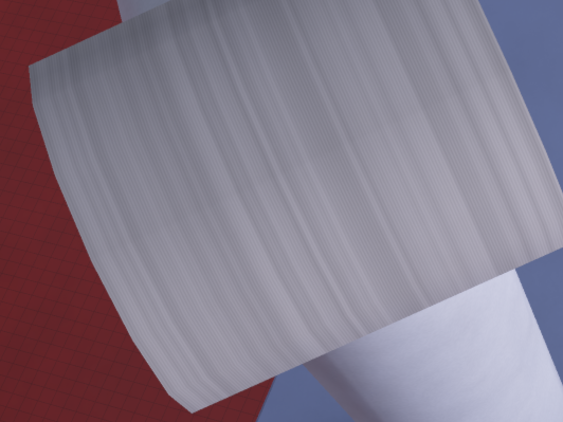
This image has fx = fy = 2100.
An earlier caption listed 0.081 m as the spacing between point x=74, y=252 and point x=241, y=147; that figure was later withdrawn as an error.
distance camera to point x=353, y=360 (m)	0.435
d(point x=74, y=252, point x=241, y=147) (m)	1.92
